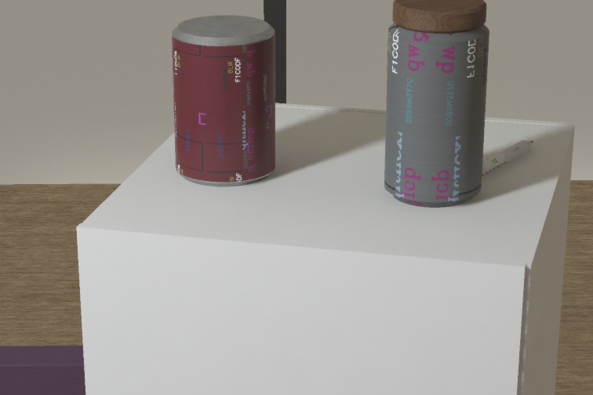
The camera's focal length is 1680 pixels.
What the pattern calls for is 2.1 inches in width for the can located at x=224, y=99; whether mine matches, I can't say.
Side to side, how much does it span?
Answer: 2.9 inches
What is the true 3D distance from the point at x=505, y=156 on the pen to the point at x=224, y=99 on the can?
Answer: 8.7 inches
